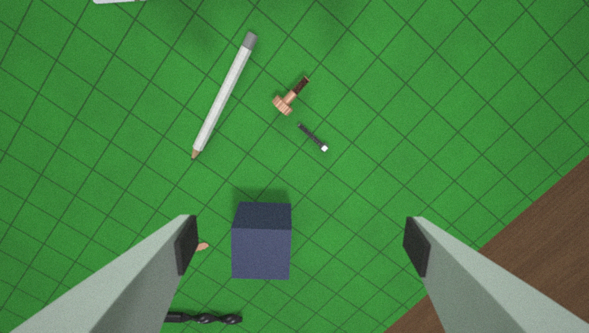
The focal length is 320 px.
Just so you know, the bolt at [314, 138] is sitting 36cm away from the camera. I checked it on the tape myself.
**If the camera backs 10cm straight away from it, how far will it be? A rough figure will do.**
46cm

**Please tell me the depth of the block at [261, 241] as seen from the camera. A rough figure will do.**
34cm

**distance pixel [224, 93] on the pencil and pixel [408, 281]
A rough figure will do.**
34cm

